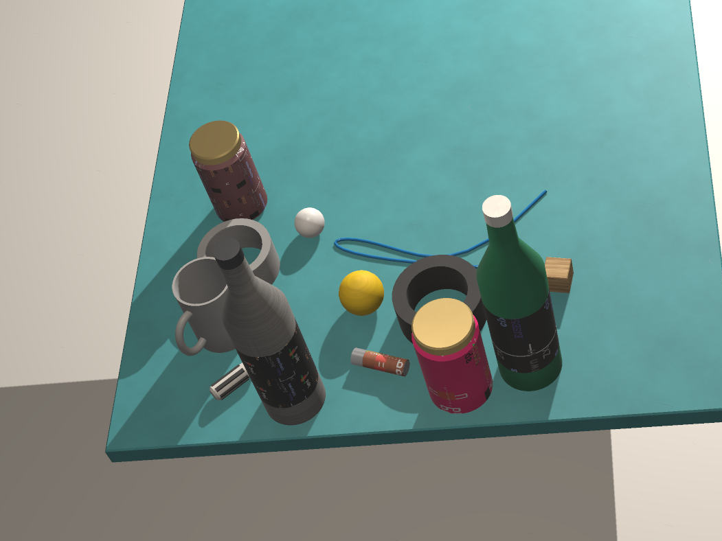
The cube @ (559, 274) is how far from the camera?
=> 1.78 metres
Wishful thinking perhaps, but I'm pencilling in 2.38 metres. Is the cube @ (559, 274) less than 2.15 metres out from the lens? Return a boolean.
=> true
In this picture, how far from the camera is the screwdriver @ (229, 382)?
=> 1.8 metres
